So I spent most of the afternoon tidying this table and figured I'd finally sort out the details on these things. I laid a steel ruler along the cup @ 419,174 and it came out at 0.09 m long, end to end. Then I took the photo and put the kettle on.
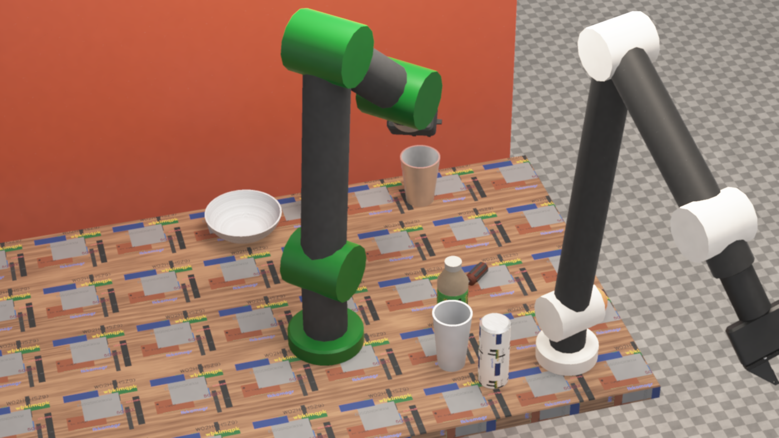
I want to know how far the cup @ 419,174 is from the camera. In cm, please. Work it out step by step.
True span = 9.0 cm, as given
Edges: (420, 145), (420, 206)
Span in the image = 206 - 145 = 61 px
Focal length ≈ 1740 px
Distance = focal length * true span / span in the image = 1740 * 9.0 / 61 = 256.7 cm
